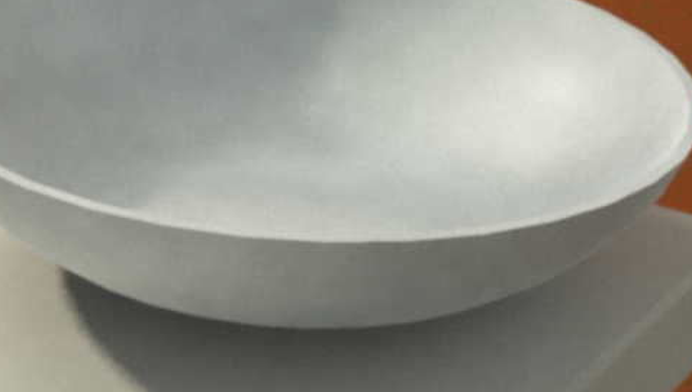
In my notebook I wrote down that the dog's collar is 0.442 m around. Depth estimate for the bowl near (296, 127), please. Approx. 0.574 m
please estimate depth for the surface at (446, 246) Approx. 0.435 m
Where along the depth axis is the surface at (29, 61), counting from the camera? Approx. 0.553 m
